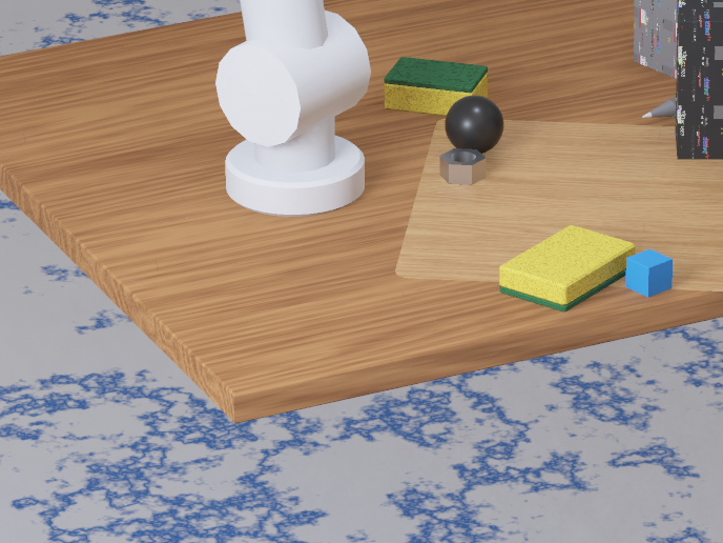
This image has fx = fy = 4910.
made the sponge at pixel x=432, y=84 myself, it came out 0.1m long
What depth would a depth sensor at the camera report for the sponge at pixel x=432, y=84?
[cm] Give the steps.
Real size = 10.0 cm (as stated)
Opposite edges: (384, 81), (487, 93)
Size in pixels = sqrt((487 - 384)^2 + (93 - 81)^2) = 104 px
Distance from the camera = focal length * real size / size in pixels = 4910 * 10.0 / 104 = 472.1 cm
